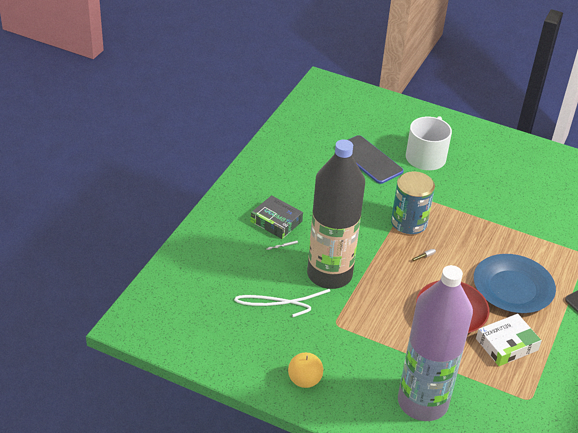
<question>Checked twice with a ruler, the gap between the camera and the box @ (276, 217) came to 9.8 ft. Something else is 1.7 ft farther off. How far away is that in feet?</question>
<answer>Going by the figure you gave, it's 11.5 ft.</answer>
